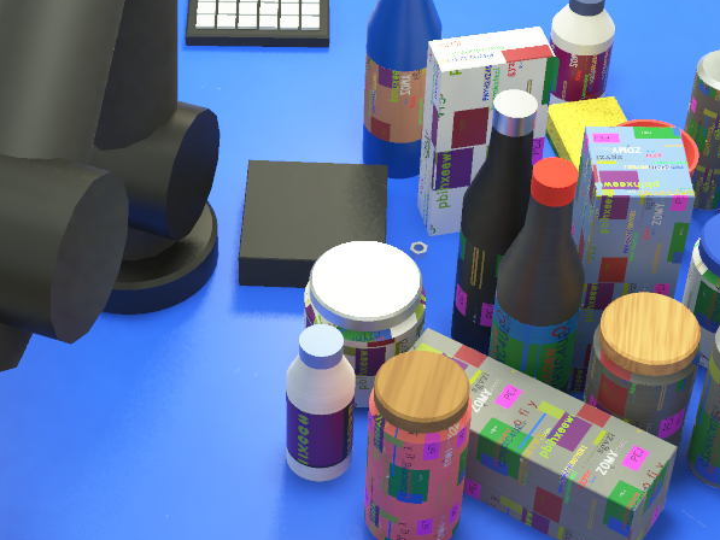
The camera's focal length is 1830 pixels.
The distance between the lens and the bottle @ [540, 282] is 124 centimeters.
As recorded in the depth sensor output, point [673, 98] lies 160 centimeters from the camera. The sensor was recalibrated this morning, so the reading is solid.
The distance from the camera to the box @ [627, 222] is 123 centimeters.
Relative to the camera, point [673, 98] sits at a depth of 160 centimeters.
